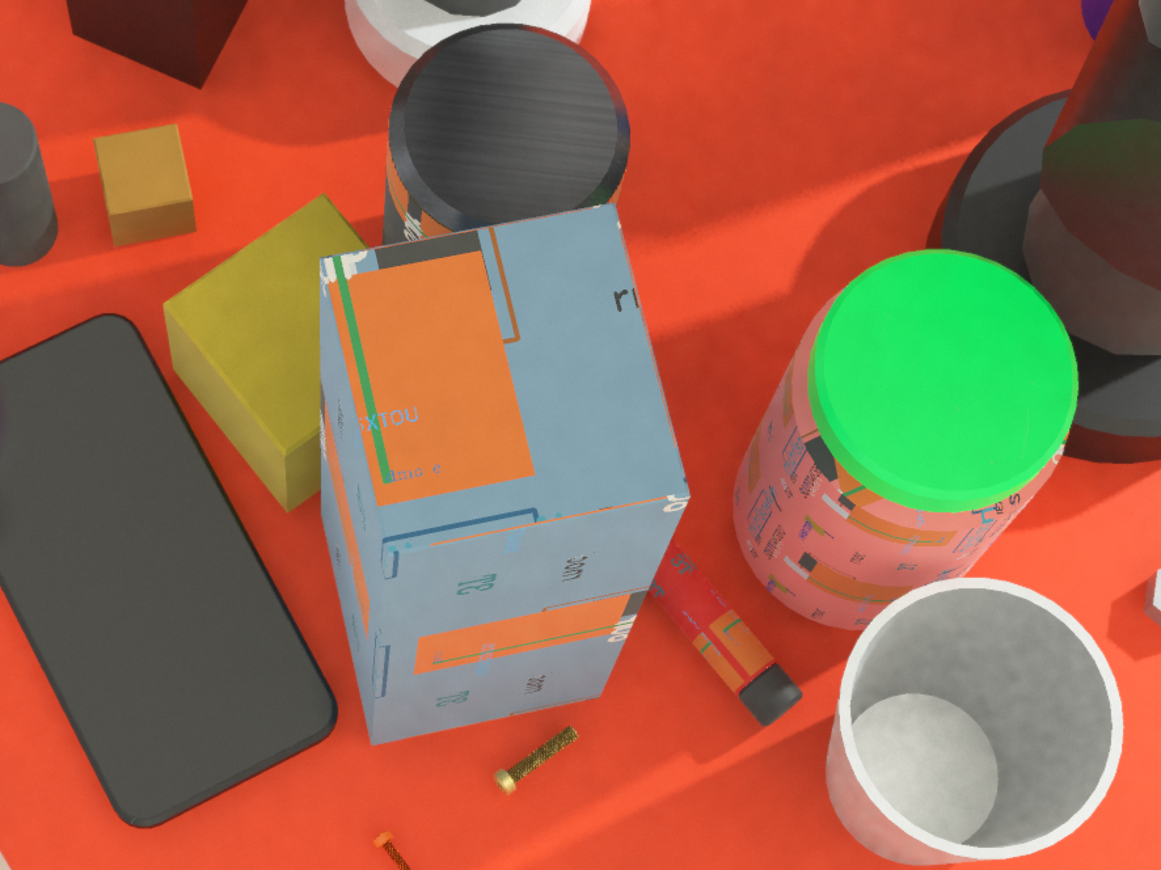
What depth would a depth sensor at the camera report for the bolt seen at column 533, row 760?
780 mm
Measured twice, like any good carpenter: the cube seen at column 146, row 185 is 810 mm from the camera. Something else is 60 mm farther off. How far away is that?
870 mm
